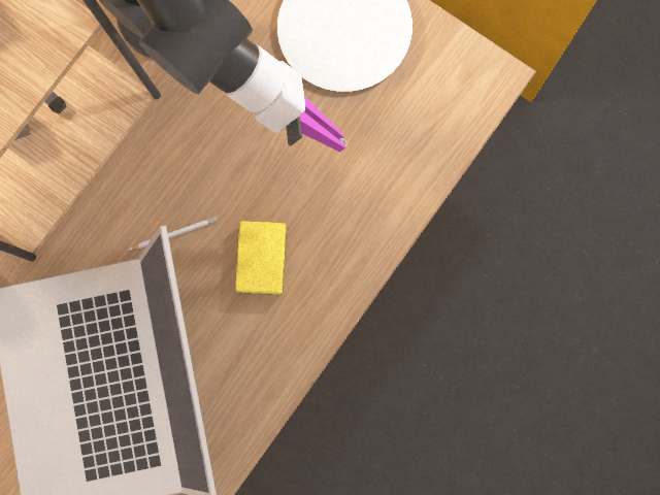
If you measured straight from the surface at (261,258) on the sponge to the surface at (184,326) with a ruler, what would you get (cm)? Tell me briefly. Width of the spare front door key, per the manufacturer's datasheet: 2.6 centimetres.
Straight line: 22.8 centimeters.

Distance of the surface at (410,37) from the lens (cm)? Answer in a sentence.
Its depth is about 144.7 centimeters.

